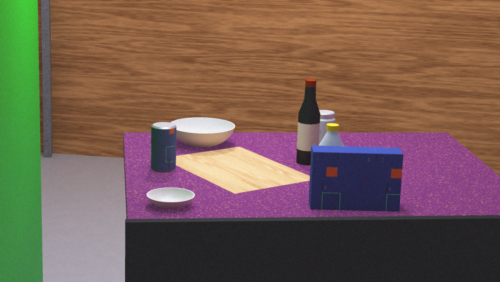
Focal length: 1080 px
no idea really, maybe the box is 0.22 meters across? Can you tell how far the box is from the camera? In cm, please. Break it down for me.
Real span: about 15.1 cm
Edges: (355, 210), (356, 146)
Span in the image = sqrt((356 - 355)^2 + (210 - 146)^2) = 64 px
Depth = focal length * real span / span in the image = 1080 * 15.1 / 64 = 254.8 cm
